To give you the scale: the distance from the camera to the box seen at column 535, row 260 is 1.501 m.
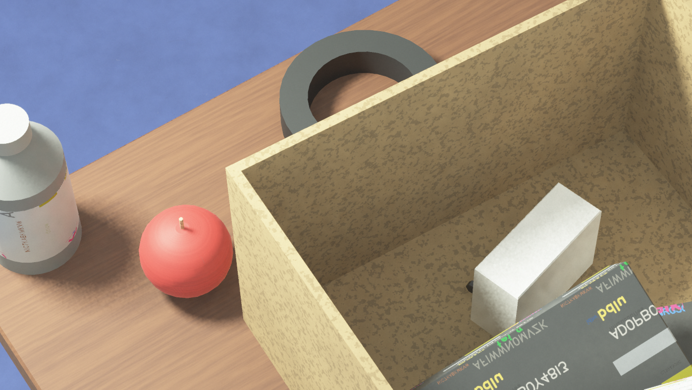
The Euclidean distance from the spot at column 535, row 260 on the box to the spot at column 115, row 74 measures 1.81 m.
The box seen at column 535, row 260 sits 1.501 m from the camera.
